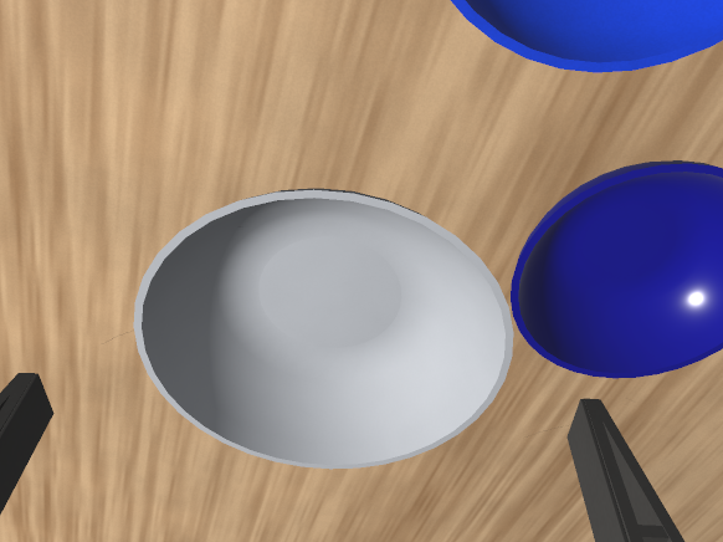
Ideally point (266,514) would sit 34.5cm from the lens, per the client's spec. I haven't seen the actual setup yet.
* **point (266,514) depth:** 39cm
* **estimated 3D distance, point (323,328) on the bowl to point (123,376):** 10.8cm
